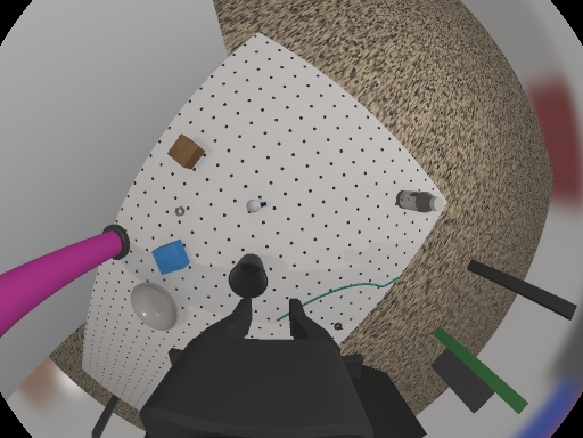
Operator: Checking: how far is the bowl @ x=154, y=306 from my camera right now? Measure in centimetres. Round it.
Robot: It's about 44 centimetres away.
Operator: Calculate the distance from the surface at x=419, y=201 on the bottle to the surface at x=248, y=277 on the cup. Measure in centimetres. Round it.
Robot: The distance is about 40 centimetres.
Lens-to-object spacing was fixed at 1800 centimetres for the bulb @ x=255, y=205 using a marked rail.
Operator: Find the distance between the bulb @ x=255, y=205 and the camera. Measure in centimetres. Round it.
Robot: 1800 centimetres can't be right. It looks like about 41 centimetres.
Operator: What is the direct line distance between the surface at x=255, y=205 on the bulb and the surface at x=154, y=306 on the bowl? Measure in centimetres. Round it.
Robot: Approximately 39 centimetres.
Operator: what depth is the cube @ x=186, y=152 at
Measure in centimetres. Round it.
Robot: 36 centimetres from the camera.
